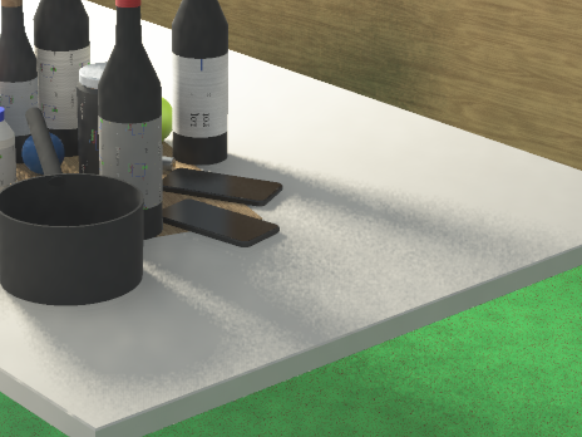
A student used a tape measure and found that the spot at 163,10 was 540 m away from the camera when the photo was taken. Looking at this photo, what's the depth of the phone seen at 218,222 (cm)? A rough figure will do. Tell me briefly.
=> I'd estimate 212 cm.
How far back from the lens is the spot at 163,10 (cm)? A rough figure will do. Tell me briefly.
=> Roughly 540 cm. The 540 m figure must have the wrong number or unit.
